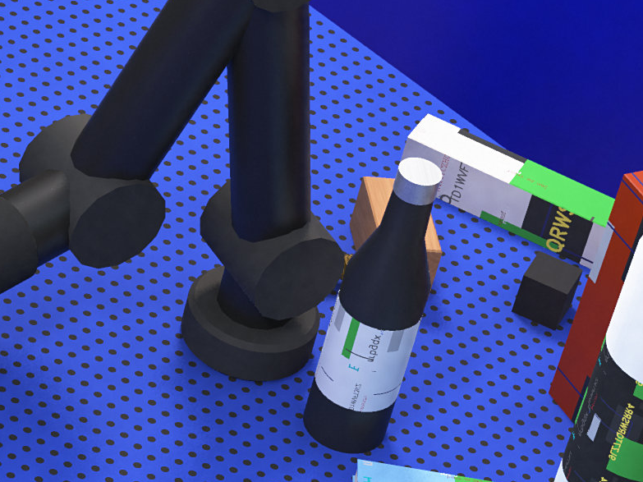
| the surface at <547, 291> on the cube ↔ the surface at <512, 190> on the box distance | 0.11 metres. |
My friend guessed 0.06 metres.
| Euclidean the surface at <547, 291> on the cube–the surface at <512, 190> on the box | 0.11 metres. |
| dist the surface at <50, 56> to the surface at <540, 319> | 0.45 metres. |
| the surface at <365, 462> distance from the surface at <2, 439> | 0.25 metres. |
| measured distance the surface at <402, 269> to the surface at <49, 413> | 0.27 metres. |
